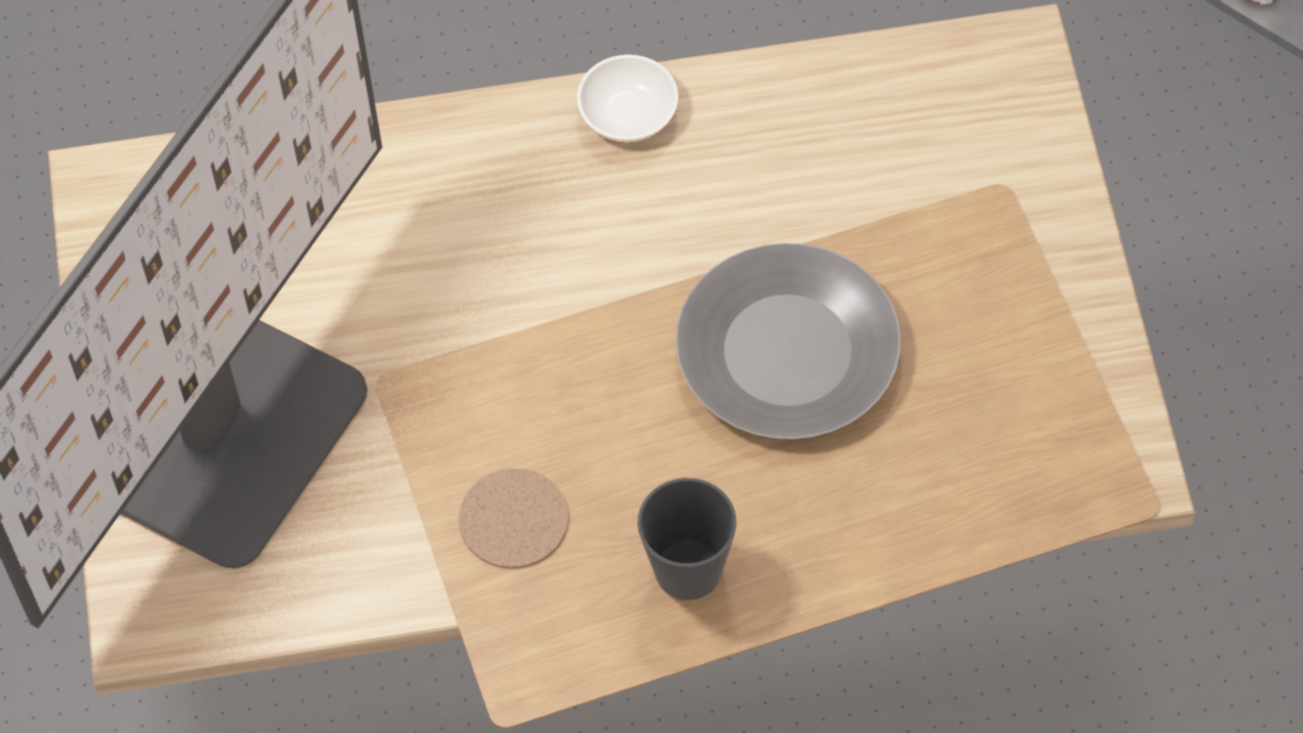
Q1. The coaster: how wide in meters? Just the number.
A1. 0.09

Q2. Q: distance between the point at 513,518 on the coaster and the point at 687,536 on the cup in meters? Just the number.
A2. 0.15

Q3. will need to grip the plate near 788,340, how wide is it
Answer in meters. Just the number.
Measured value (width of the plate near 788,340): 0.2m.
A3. 0.2

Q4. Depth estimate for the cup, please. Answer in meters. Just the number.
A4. 2.86

